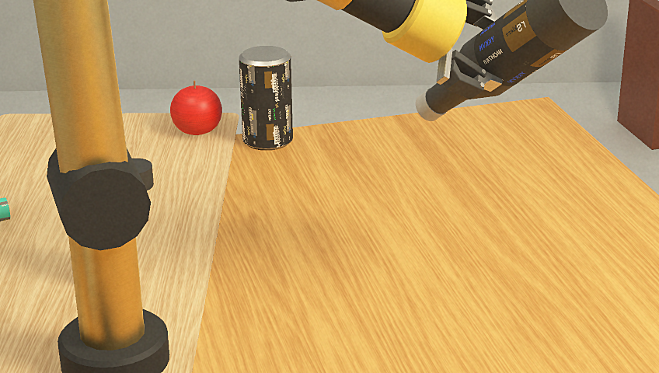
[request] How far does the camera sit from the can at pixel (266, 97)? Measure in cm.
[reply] ~158.6 centimeters
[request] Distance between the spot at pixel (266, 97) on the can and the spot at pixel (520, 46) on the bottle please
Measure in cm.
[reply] ~52 centimeters
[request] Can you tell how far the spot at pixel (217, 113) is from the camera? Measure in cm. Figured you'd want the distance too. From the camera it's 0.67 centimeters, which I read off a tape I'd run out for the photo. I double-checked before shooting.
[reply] That 0.67 centimeters doesn't fit this picture. I'd estimate 164.5 centimeters.
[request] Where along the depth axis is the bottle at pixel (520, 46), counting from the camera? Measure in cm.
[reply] ~113.1 centimeters
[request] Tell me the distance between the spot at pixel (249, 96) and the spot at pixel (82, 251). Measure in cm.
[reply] ~52.5 centimeters
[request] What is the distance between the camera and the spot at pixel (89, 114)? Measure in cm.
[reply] ~104.9 centimeters
